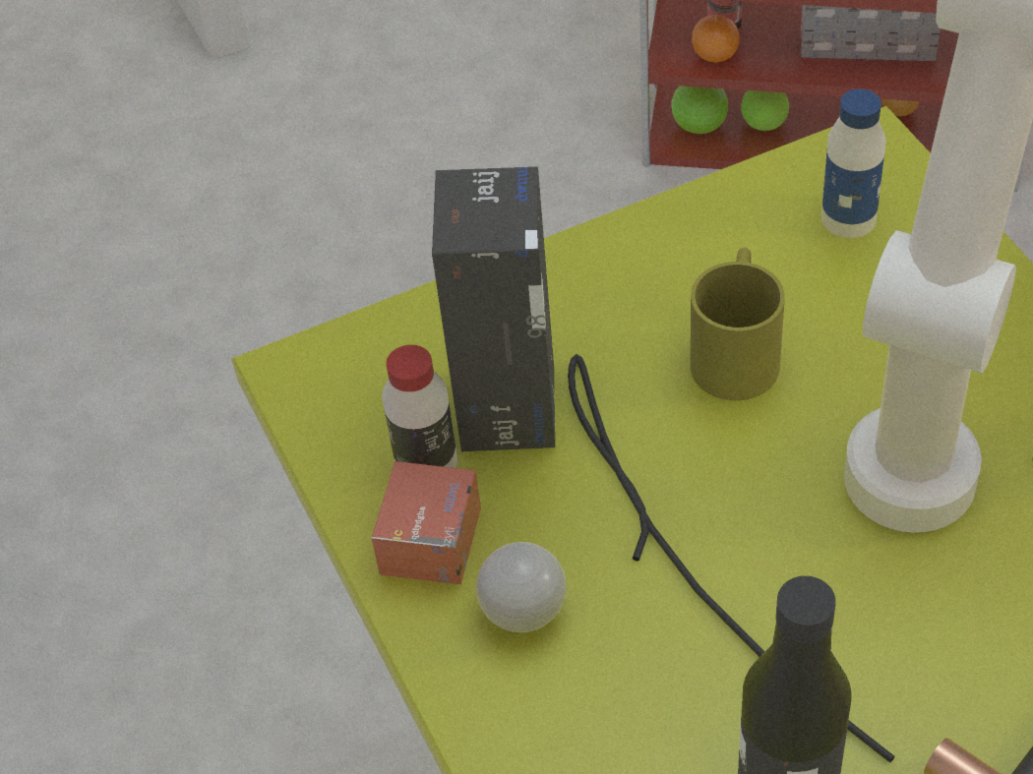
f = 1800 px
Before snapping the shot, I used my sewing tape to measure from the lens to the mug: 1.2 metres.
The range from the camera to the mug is 1.2 metres.
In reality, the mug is 0.06 metres wide.
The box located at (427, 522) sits 1.12 metres from the camera.
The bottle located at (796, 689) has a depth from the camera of 0.91 metres.
